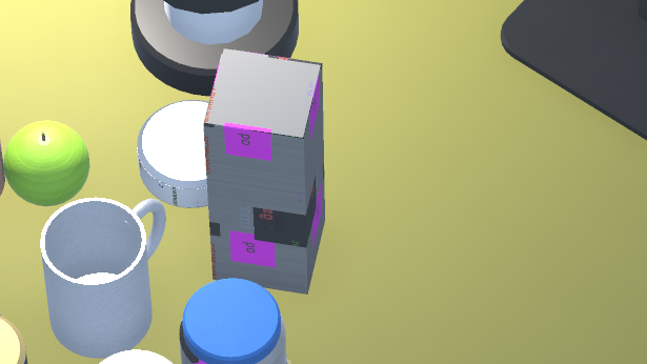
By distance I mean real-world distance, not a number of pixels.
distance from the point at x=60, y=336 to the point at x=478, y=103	0.39 meters
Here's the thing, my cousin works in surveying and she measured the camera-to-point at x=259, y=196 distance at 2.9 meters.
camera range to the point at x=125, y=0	3.16 meters
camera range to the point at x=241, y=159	2.87 meters
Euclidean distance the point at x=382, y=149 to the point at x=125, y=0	0.26 meters
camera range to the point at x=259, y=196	2.9 meters
